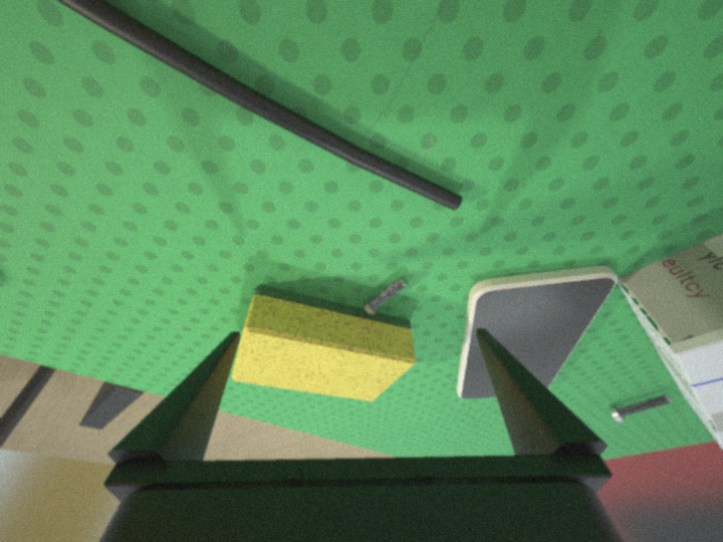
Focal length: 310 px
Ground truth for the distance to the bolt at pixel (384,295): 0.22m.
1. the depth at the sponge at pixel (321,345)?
Around 0.21m.
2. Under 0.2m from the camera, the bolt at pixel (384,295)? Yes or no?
No.
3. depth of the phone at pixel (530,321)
Around 0.24m.
